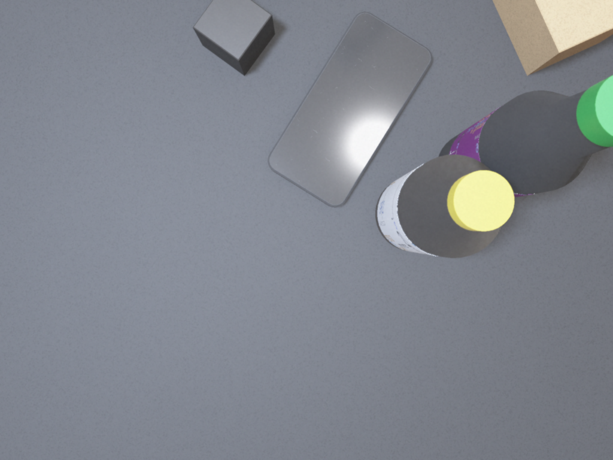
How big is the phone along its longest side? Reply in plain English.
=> Around 6 inches, longest side.
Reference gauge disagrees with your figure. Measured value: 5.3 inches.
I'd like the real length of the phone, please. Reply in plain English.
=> 5.3 inches.
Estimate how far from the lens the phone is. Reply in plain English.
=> It's 16.2 inches away.
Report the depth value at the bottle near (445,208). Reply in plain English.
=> The camera is 10.6 inches from the bottle near (445,208).
